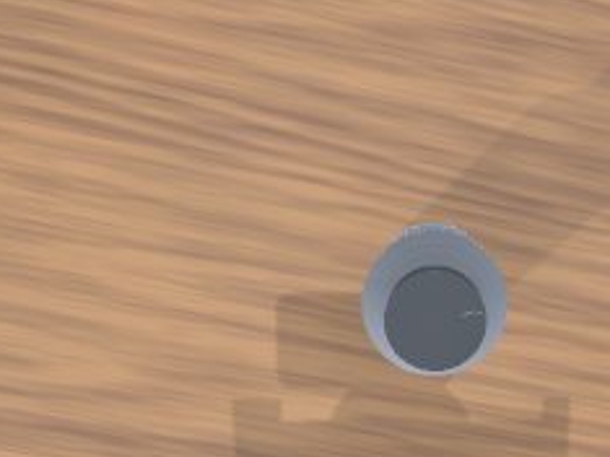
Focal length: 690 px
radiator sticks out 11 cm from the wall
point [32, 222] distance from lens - 32 cm
